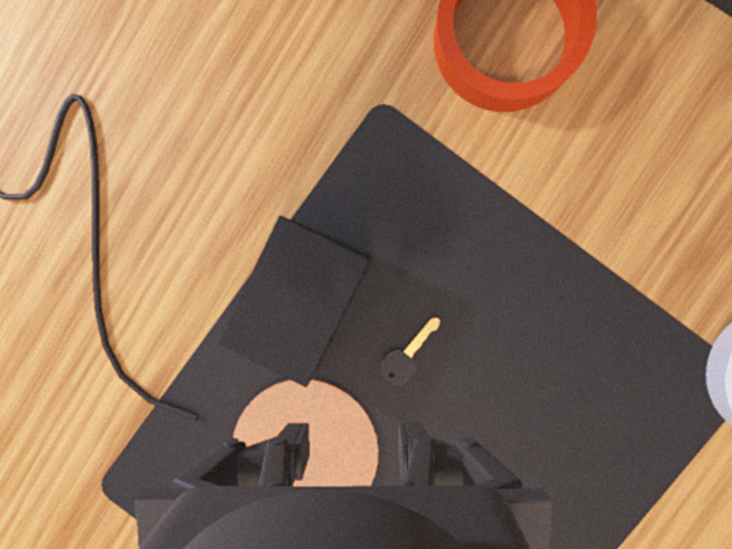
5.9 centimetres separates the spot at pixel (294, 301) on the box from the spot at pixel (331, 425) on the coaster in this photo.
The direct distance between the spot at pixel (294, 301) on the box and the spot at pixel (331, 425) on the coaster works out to 5.9 centimetres.
